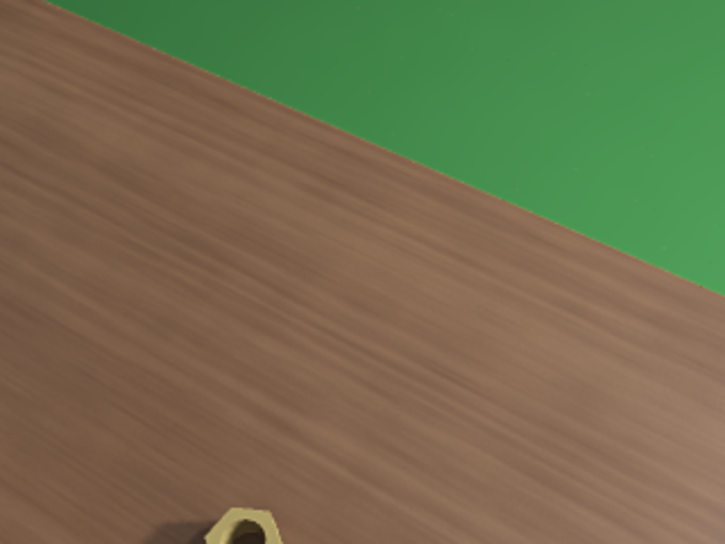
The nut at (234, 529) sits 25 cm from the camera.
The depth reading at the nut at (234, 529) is 25 cm.
